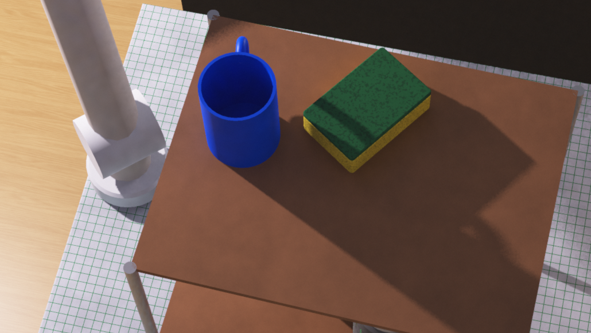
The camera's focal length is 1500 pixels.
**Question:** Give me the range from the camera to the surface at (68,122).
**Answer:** 8.9 feet

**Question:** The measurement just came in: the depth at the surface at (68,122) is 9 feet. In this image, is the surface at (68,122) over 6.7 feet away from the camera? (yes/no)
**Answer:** Yes

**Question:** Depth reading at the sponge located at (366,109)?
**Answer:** 4.8 feet

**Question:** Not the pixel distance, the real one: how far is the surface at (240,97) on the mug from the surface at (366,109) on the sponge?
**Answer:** 0.4 feet

